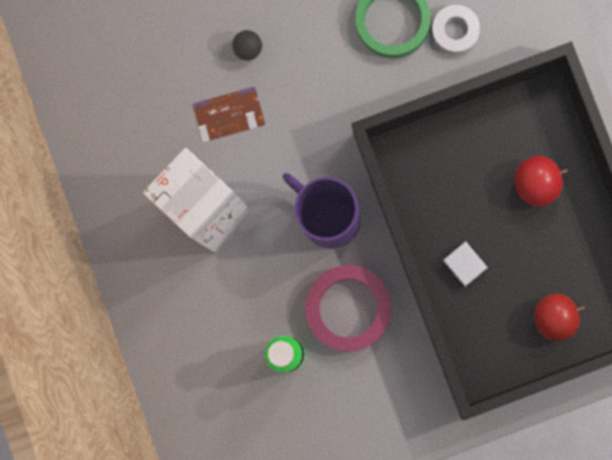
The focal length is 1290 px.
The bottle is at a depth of 1.59 meters.
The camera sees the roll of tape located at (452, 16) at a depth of 1.7 meters.
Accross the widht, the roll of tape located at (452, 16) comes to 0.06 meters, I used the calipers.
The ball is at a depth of 1.64 meters.
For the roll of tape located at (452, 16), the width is 0.06 meters.
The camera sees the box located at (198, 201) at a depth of 1.46 meters.
